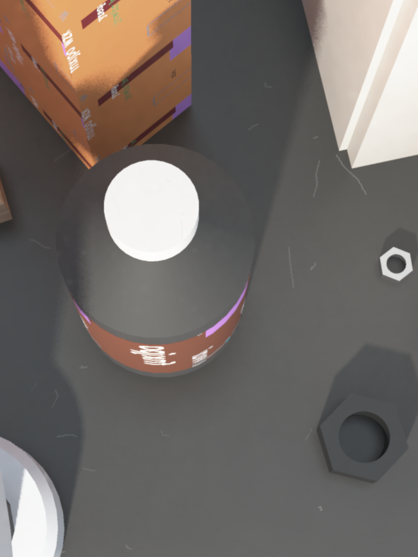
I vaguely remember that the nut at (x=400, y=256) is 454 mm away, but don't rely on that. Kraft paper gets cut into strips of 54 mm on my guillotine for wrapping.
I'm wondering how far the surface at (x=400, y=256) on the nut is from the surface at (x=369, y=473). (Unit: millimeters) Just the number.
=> 94
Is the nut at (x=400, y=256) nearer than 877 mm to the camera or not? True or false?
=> True
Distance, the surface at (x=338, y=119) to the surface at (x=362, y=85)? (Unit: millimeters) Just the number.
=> 68
